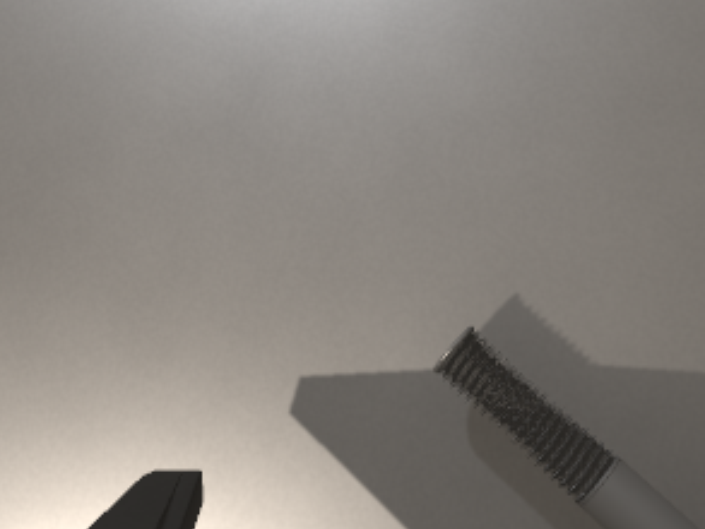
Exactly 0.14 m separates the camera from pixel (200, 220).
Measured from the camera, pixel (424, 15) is 0.136 m away.
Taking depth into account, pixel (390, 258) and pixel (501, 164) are 0.02 m apart.
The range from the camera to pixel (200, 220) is 0.14 m.
